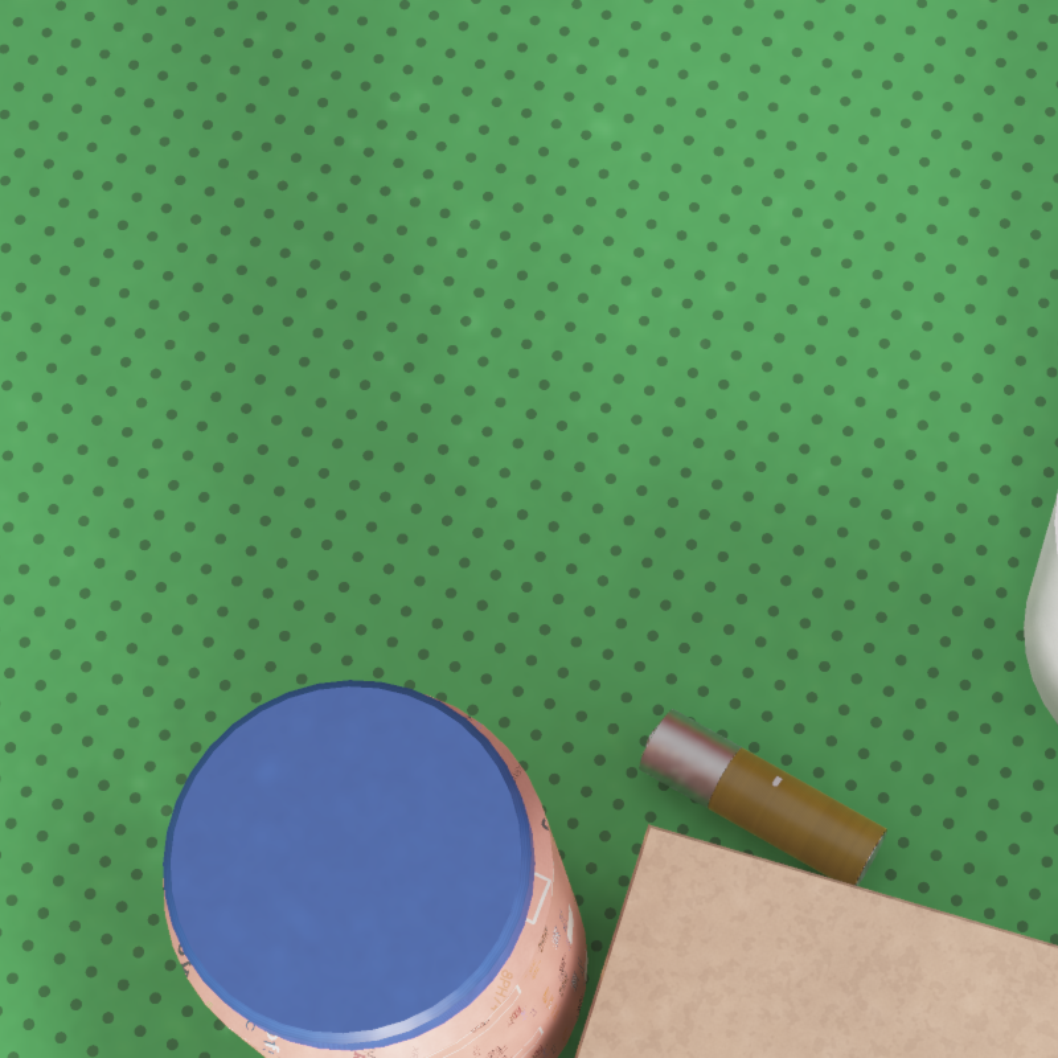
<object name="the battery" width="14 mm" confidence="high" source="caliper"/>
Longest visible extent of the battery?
53 mm
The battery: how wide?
14 mm
